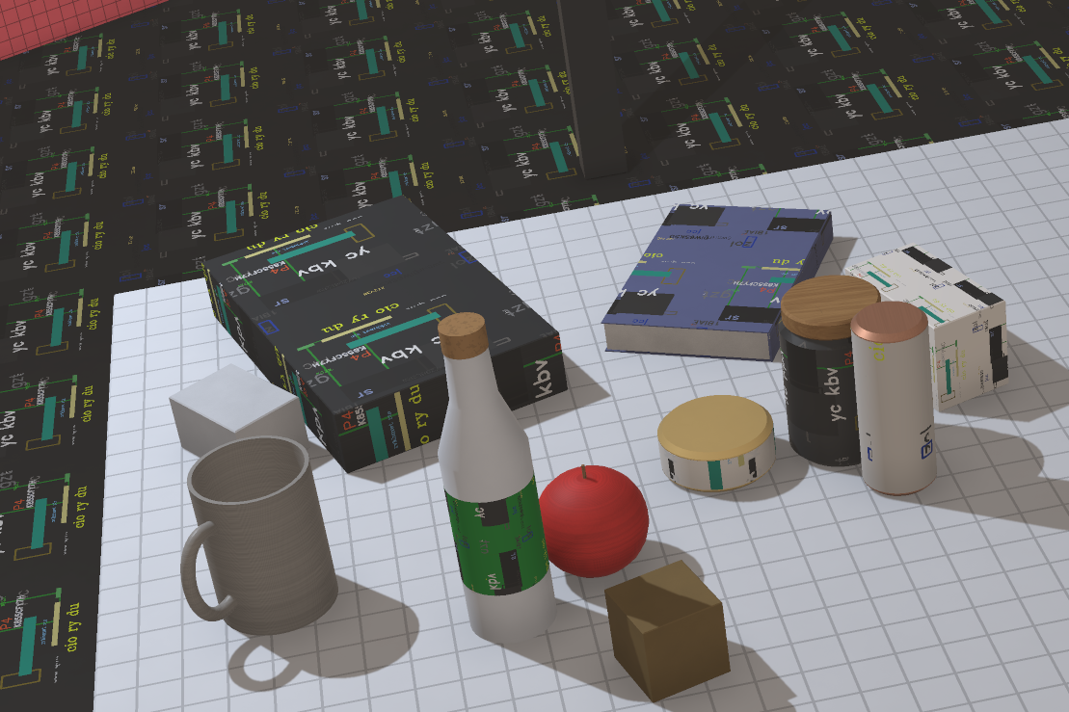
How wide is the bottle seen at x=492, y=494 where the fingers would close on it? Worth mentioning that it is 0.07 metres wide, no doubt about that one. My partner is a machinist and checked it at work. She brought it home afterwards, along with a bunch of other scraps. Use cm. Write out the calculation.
True size ≈ 7.0 cm (your figure)
So the width is 7.0 cm.
